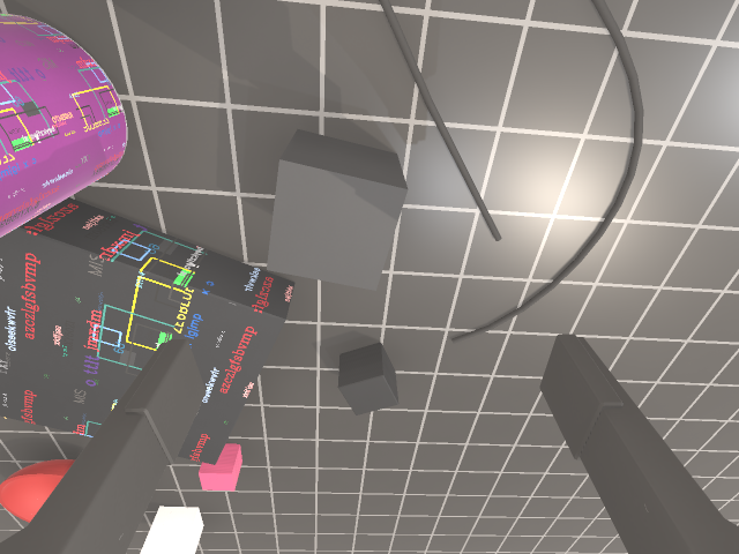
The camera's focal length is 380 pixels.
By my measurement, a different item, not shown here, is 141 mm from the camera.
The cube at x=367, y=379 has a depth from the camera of 225 mm.
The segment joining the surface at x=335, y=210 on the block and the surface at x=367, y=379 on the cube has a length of 118 mm.
